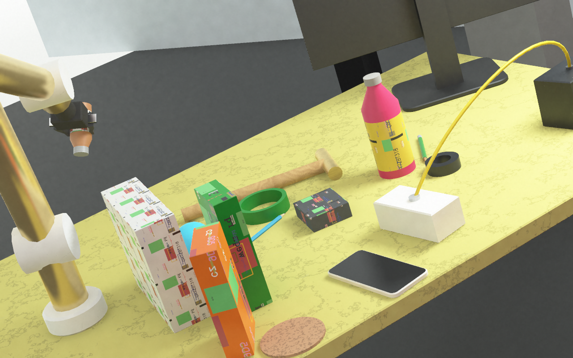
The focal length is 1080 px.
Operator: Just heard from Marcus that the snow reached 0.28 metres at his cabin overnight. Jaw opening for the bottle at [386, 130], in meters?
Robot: About 0.07 meters.
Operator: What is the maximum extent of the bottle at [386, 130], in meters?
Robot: About 0.19 meters.
